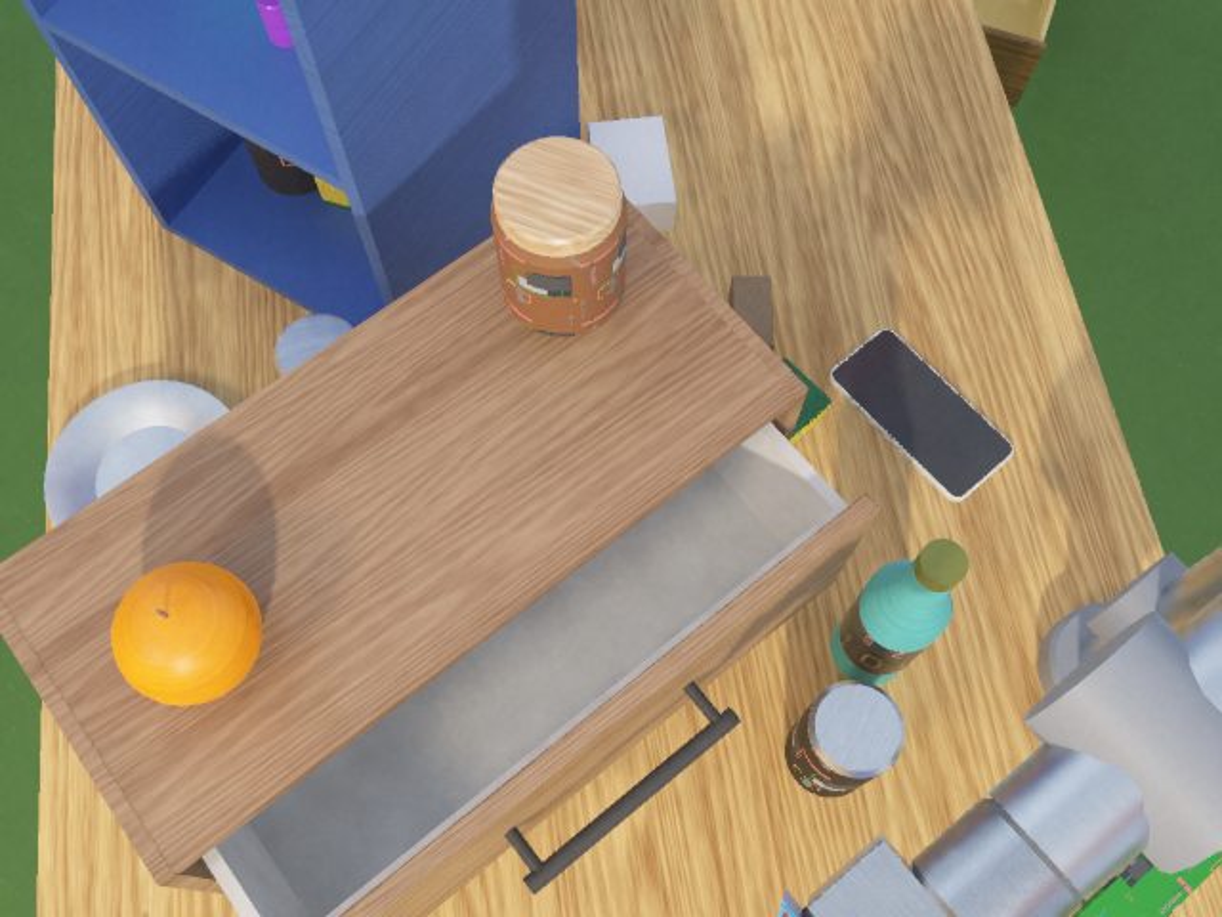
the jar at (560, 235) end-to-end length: 111 mm
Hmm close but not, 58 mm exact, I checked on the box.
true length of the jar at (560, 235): 58 mm
